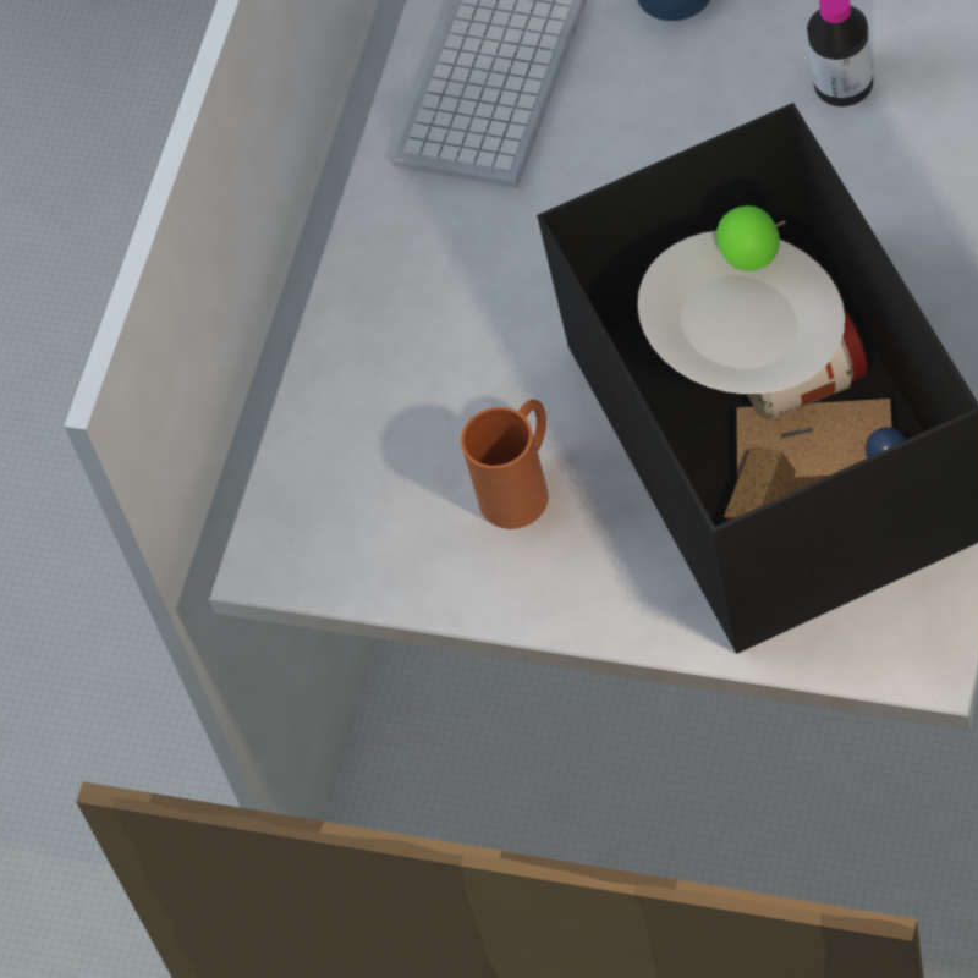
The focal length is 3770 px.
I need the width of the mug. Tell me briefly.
roughly 0.2ft

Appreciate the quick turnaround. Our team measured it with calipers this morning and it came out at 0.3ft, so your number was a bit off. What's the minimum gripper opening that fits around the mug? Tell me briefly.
0.3ft

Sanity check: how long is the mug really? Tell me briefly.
0.5ft.

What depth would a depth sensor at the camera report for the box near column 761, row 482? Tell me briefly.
Depth: 14.5ft.

